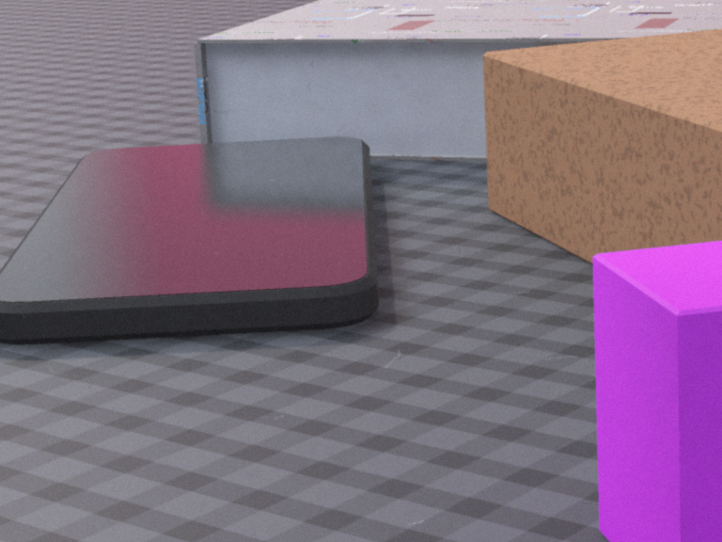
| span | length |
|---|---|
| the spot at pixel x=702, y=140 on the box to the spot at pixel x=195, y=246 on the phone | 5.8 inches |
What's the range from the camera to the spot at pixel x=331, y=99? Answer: 26.9 inches
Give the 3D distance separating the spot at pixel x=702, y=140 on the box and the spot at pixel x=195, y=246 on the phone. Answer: 5.8 inches
